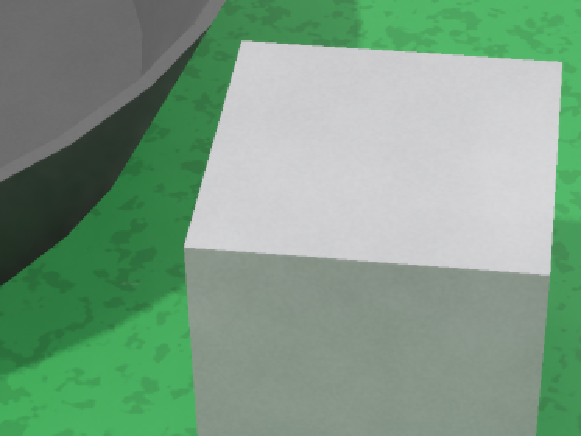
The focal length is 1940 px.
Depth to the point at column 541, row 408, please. 13.3 inches
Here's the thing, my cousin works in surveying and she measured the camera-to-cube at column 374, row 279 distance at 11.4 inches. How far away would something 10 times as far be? 114 inches
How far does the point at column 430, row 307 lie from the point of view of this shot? 11.5 inches
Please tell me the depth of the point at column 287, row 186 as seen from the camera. 11.9 inches
